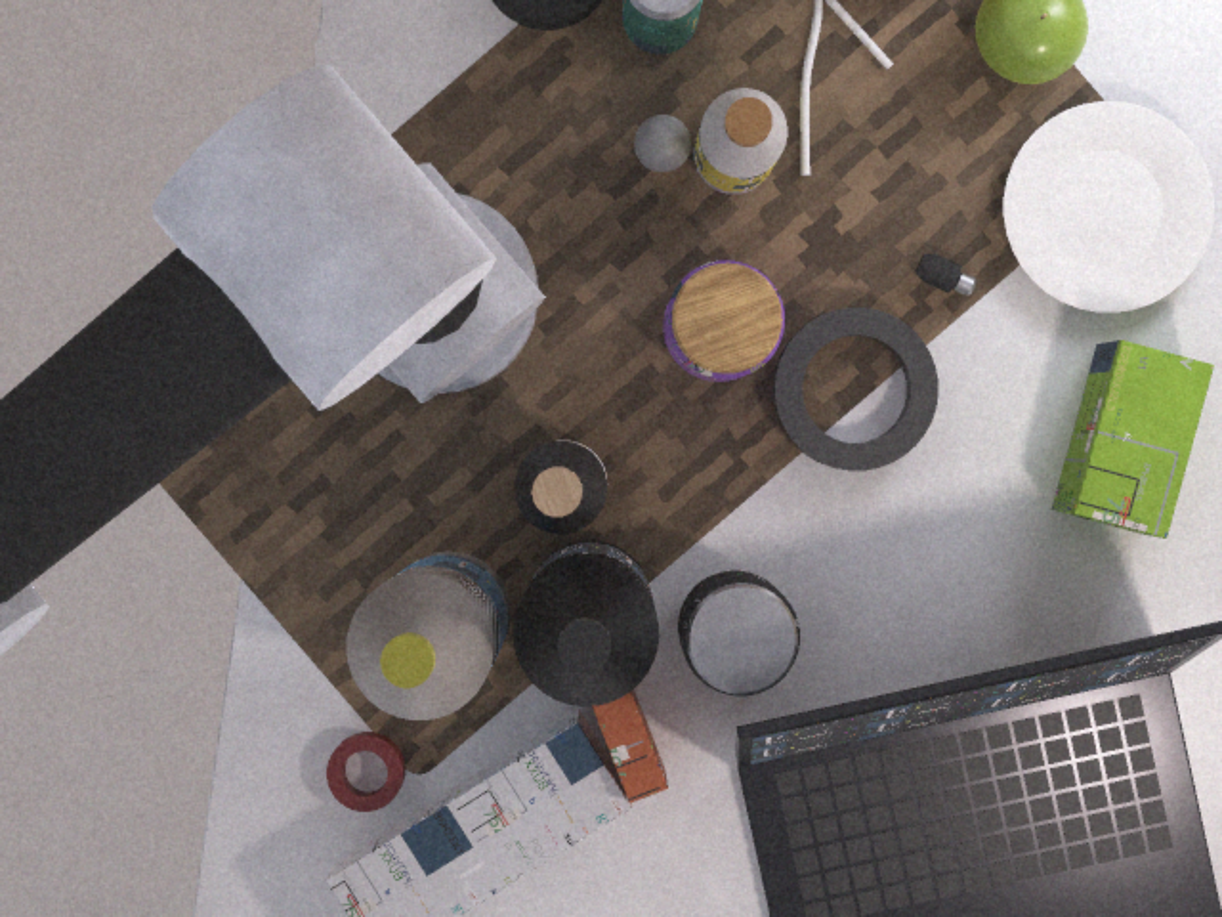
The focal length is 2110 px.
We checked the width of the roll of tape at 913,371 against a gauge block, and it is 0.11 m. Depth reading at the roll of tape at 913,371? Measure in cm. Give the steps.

Actual size = 11.0 cm (your figure)
Endpoints: (774, 389), (938, 389)
Size in pixels = 938 − 774 = 164 px
Distance = focal length × actual size / size in pixels = 2110 × 11.0 / 164 = 141.5 cm
